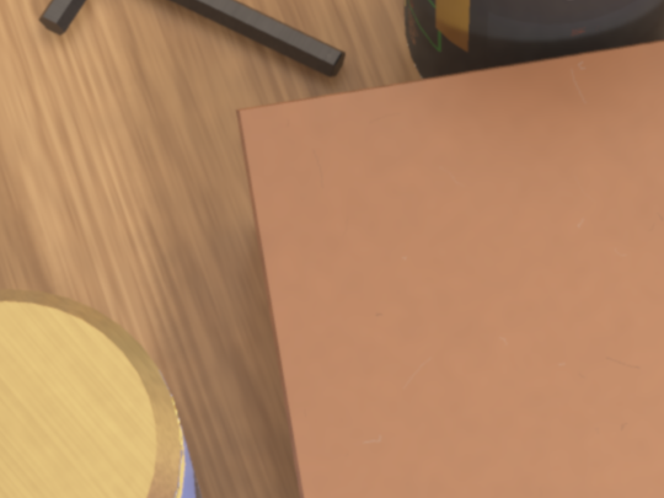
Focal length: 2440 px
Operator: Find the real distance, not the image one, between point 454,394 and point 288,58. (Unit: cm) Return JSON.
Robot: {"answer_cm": 13}
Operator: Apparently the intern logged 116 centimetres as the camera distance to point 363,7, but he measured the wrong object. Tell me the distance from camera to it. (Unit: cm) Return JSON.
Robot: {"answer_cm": 61}
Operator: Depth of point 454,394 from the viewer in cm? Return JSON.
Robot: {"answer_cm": 51}
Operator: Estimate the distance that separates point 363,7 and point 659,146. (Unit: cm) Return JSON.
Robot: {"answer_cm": 11}
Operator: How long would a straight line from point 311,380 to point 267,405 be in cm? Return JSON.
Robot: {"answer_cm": 7}
